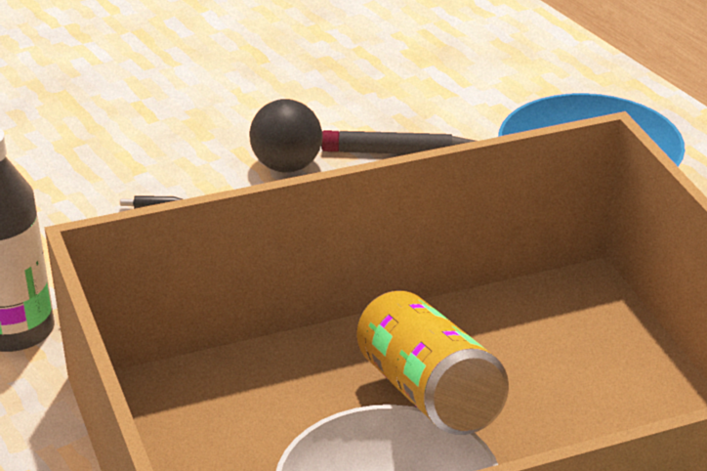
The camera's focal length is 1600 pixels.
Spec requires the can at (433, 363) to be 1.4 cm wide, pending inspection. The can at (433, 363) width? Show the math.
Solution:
Depth ~ 95.5 cm
Edges: (402, 392), (461, 330)
Span in pixels = sqrt((461 - 402)**2 + (392 - 330)**2) = 86 px
True span = depth * span in pixels / focal length = 95.5 * 86 / 1600 = 5.1 cm
